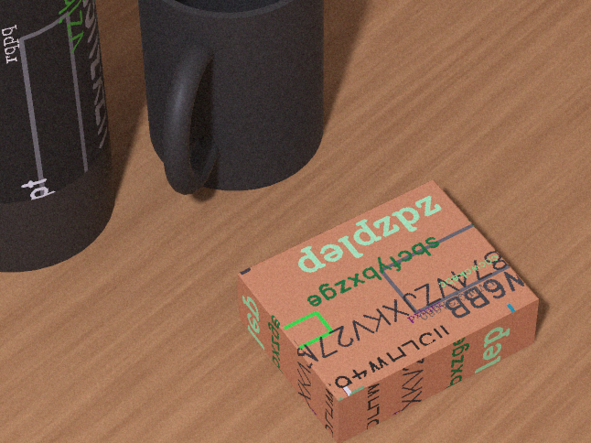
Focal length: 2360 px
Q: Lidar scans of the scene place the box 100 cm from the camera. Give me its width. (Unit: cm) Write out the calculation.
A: Distance ≈ 100.0 cm, as given
Opposite edges: (276, 364), (496, 251)
Span in pixels = sqrt((496 - 276)^2 + (364 - 251)^2) = 247 px
True span = distance * span in pixels / focal length = 100.0 * 247 / 2360 = 10.5 cm
